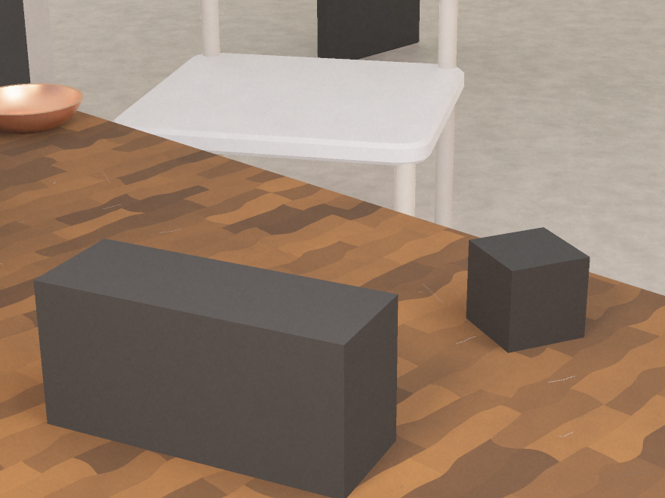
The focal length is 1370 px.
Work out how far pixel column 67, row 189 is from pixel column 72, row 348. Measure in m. About 0.295 m.
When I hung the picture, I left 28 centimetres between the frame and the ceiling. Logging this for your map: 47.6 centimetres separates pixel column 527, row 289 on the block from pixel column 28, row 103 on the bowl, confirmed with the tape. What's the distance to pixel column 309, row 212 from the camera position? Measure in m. About 0.778 m.
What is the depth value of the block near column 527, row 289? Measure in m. About 0.604 m.
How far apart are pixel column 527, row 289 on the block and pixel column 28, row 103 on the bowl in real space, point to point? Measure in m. 0.476 m.
